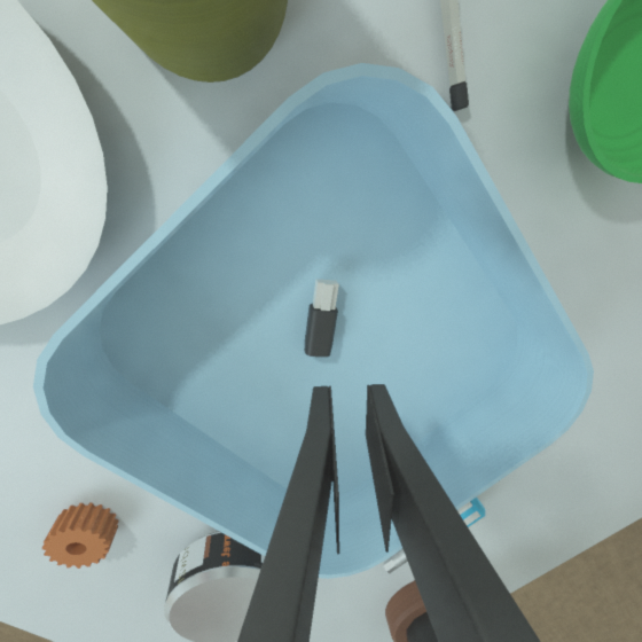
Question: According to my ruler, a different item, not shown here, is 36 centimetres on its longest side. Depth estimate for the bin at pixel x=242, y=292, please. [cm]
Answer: 19

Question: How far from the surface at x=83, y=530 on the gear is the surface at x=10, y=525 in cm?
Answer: 6

